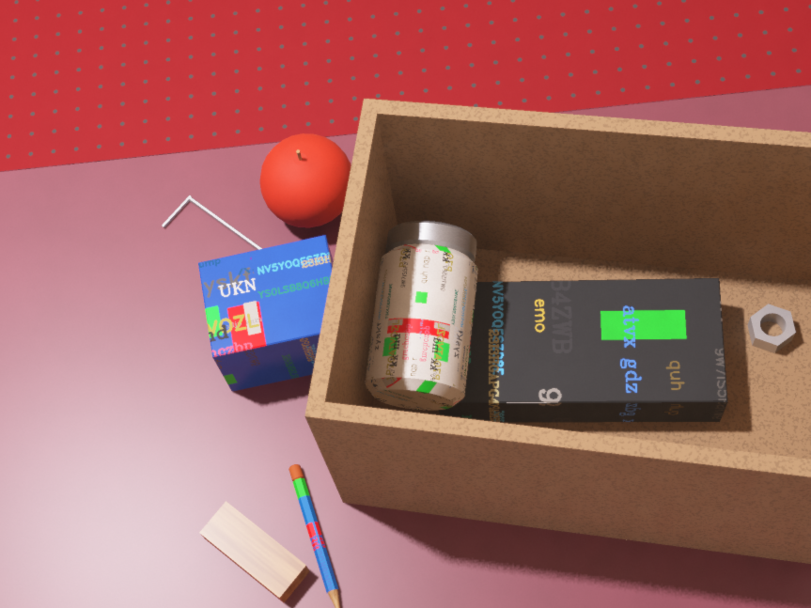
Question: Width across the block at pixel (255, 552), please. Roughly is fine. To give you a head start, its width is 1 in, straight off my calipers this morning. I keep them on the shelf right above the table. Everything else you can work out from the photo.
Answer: 1 in.

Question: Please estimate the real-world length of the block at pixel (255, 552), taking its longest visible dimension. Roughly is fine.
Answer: Roughly 3 in.

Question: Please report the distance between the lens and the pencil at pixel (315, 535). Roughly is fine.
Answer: Roughly 33 in.

